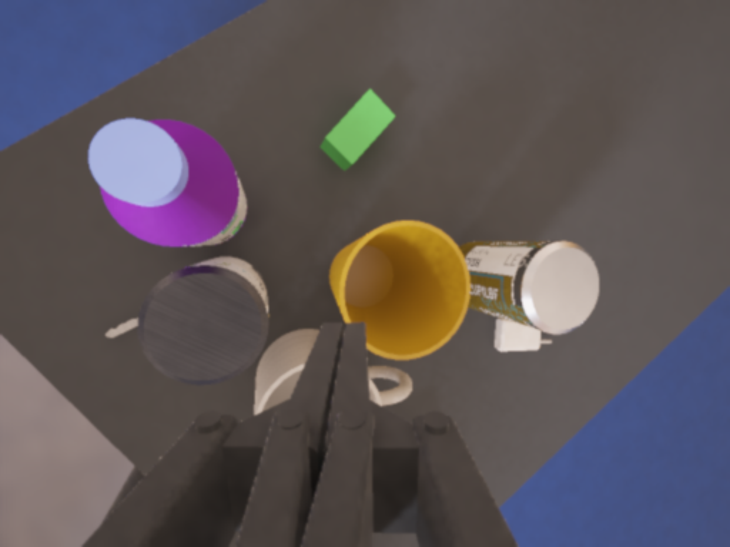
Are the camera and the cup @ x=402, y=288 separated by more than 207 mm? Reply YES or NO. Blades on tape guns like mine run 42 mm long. YES
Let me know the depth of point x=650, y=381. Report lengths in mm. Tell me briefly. Depth: 1648 mm.
